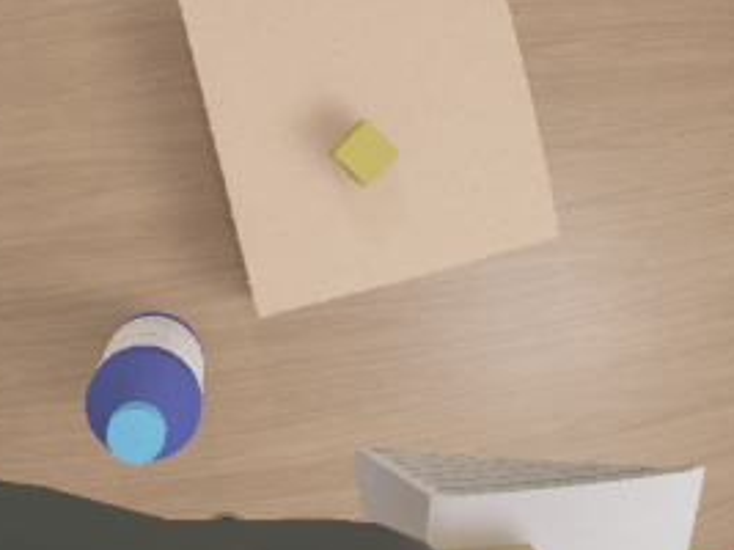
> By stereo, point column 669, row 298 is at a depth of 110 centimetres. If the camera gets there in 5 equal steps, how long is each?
22 centimetres
